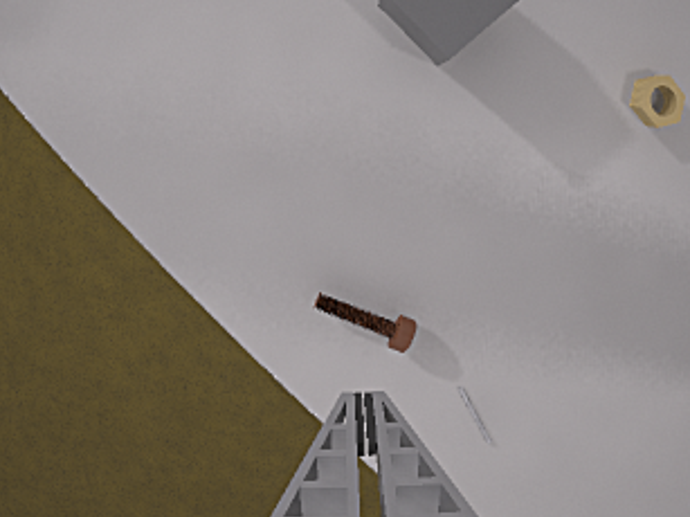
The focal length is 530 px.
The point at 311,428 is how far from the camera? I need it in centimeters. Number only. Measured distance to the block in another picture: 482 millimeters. 140
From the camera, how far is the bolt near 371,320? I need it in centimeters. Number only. 27.6
